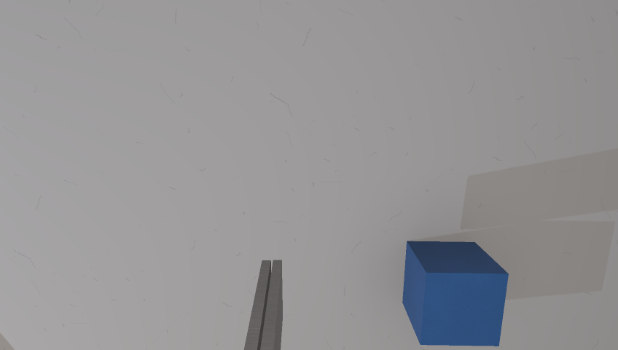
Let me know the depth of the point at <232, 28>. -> about 17.1cm
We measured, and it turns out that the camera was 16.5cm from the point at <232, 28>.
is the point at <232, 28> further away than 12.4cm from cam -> yes
